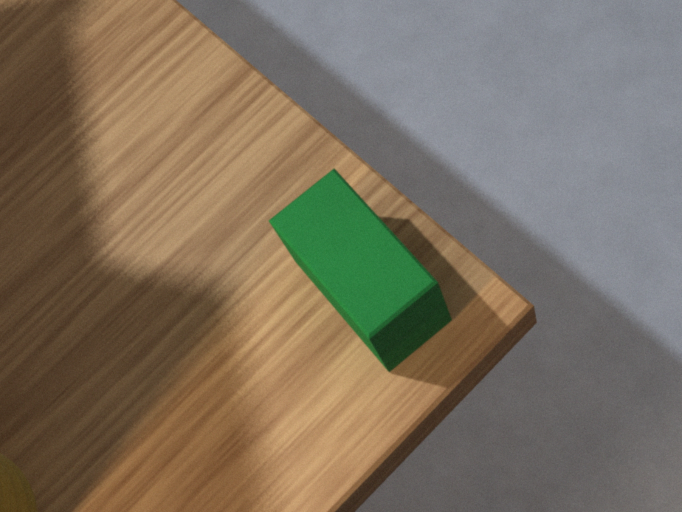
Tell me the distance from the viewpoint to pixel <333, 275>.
52.5 cm.
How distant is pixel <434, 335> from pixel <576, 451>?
86.2 cm.
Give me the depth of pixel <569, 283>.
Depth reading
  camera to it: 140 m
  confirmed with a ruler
About 144.7 cm, going by the photo. Is 140 m a typo?
